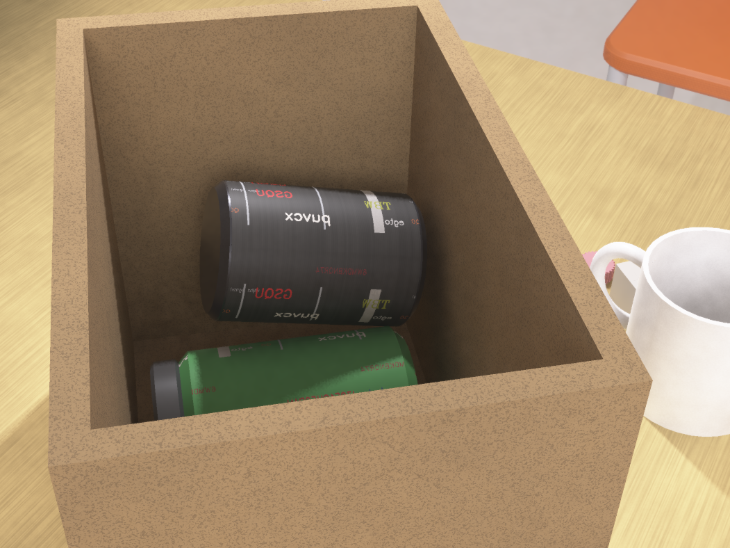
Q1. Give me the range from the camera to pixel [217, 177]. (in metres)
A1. ~0.628 m

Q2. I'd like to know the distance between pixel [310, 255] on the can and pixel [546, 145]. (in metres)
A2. ~0.384 m

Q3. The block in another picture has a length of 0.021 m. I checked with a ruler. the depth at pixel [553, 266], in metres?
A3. ~0.418 m

